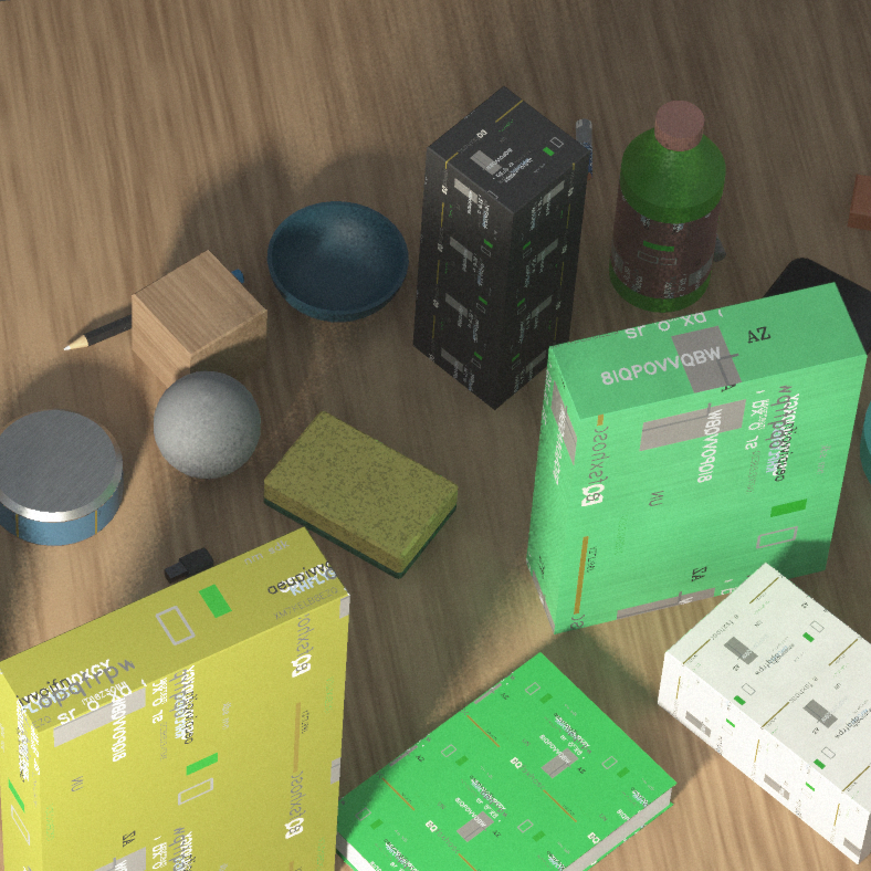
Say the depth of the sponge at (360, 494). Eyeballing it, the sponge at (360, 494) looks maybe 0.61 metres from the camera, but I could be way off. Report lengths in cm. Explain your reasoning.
True size ≈ 10.6 cm
Edges: (287, 452), (433, 535)
Size in the image = √((433 - 287)² + (535 - 452)²) = 168 px
Focal length ≈ 5060 px
Depth = focal length × true size / size in the image = 5060 × 10.6 / 168 = 319.3 cm
